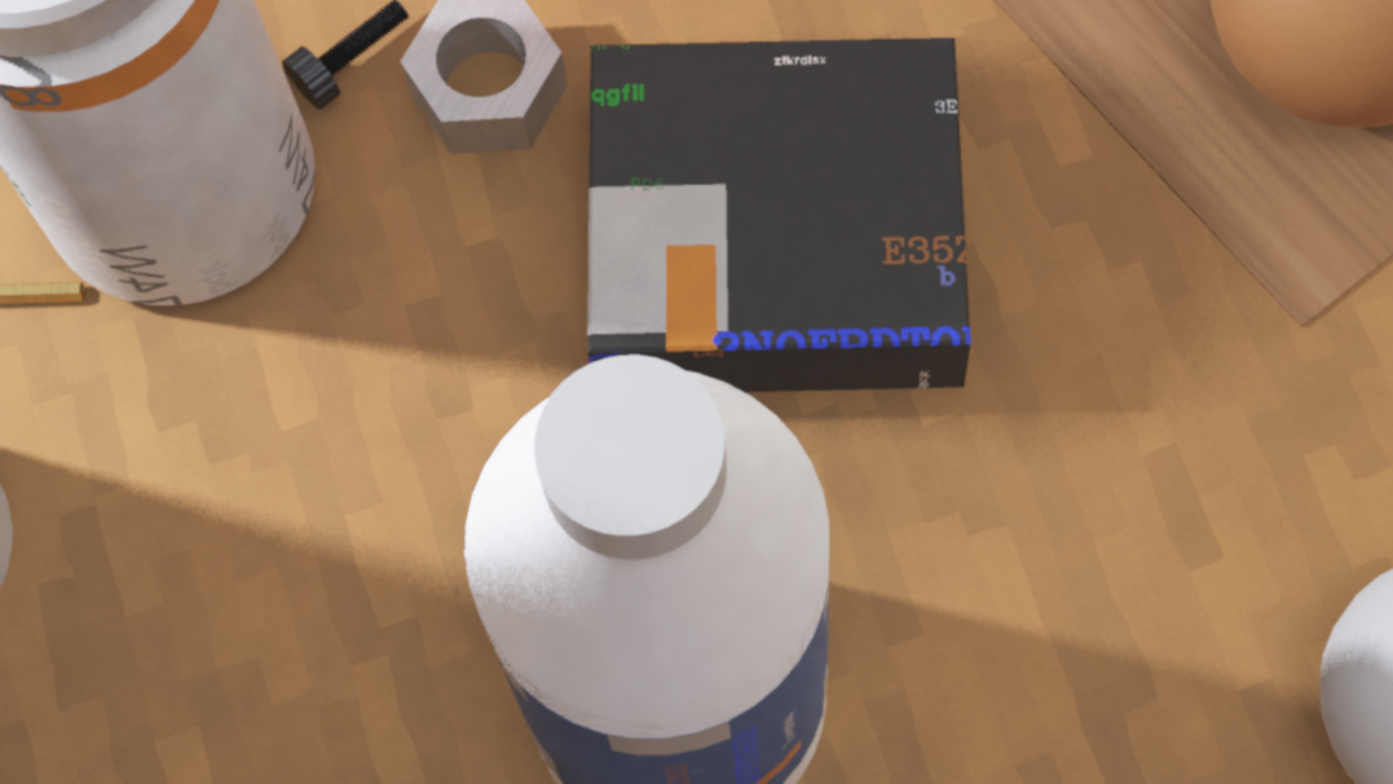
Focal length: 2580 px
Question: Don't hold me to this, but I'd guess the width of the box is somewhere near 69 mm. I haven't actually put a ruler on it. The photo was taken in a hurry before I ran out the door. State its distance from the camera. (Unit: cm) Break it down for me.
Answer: True span ≈ 8.2 cm
Edges: (588, 220), (962, 212)
Span in pixels = √((962 - 588)² + (220 - 212)²) = 374 px
Distance = focal length · true span / span in pixels = 2580 · 8.2 / 374 = 56.6 cm
